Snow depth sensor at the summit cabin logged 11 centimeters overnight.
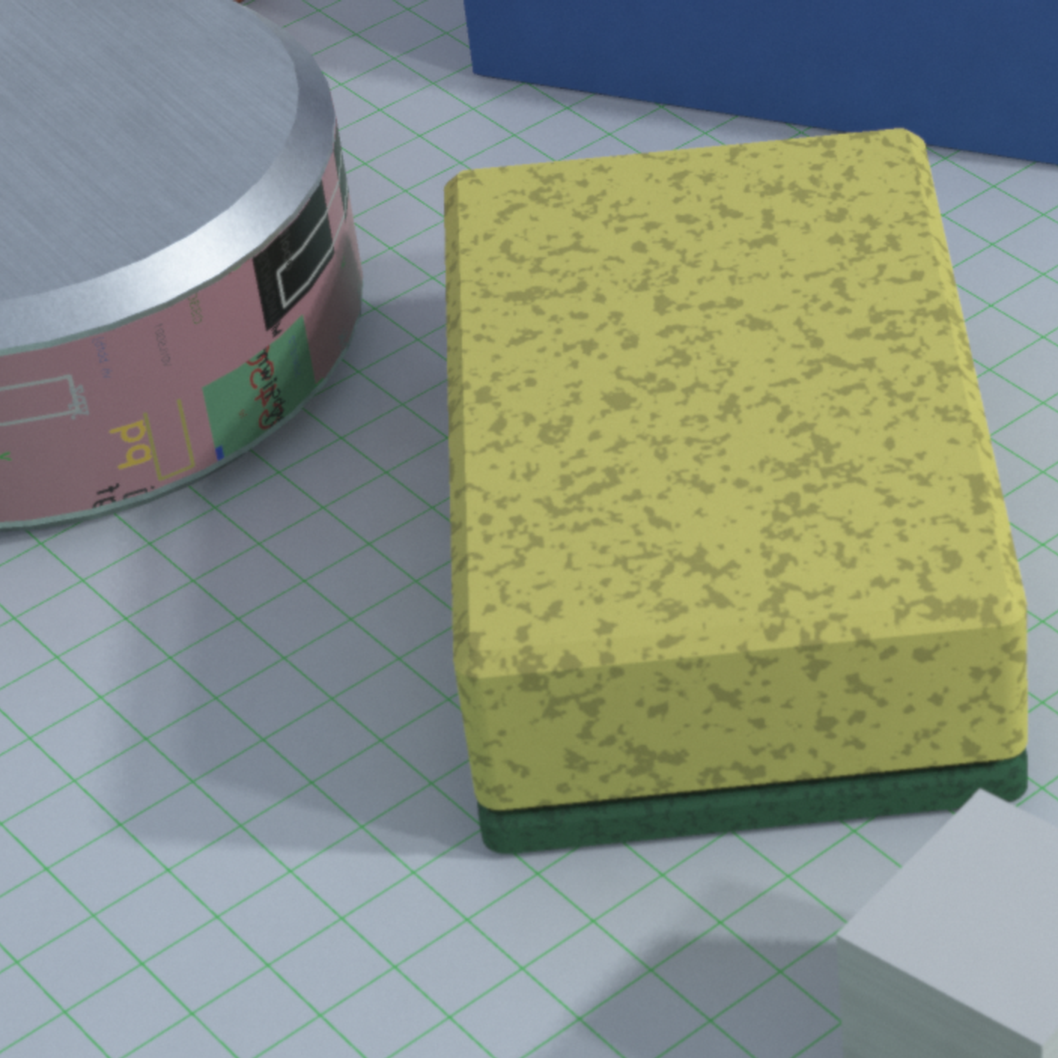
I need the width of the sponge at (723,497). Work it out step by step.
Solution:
Distance: about 35.9 cm
Opposite edges: (450, 515), (994, 460)
Apparent size = sqrt((994 - 450)^2 + (515 - 460)^2) = 547 px
Focal length: about 3260 px
Actual size = distance * apparent size / focal length = 35.9 * 547 / 3260 = 6.0 cm
